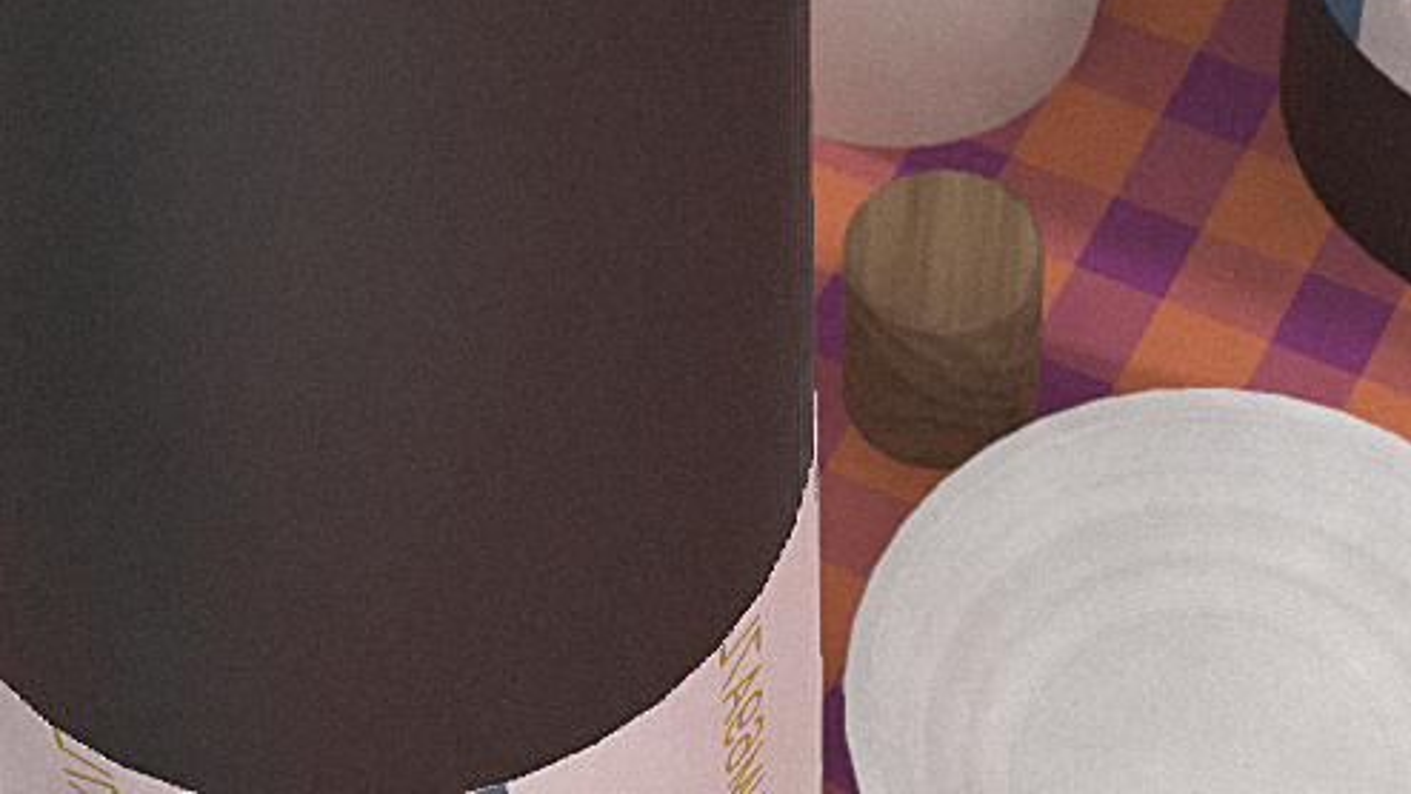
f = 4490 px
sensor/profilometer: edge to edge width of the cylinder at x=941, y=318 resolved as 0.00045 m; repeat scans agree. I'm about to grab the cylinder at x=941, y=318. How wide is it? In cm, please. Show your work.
0.00045 m can't be right, so I'll go by the picture.
Distance ≈ 60.3 cm
Endpoints: (844, 319), (1041, 319)
Span in pixels = 1041 - 844 = 197 px
Real span = distance × span in pixels / focal length = 60.3 × 197 / 4490 = 2.6 cm
